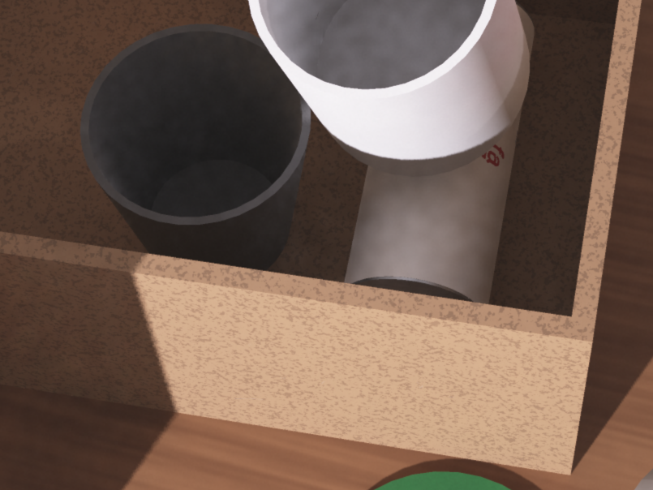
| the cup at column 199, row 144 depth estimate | 0.78 m |
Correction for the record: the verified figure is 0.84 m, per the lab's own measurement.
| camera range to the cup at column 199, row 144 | 0.84 m |
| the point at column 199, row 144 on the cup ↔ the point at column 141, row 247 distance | 0.05 m |
